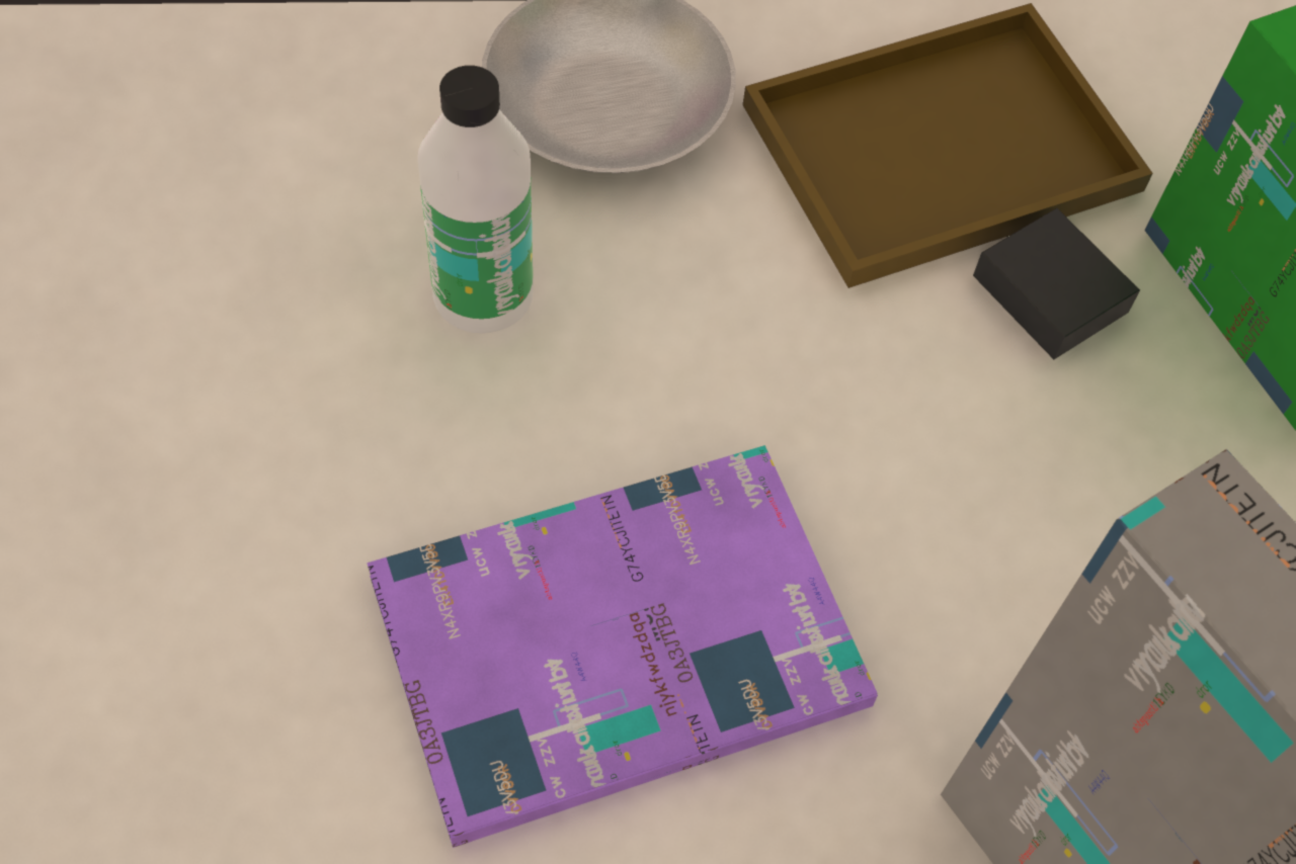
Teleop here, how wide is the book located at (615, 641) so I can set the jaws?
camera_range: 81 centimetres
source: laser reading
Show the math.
Distance from the camera = 81.0 cm (given)
Endpoints: (575, 502), (666, 775)
Span in the image = √((666 − 575)² + (775 − 502)²) = 288 px
Focal length ≈ 1650 px
Real span = distance from the camera × span in the image ÷ focal length = 81.0 × 288 ÷ 1650 = 14.1 cm
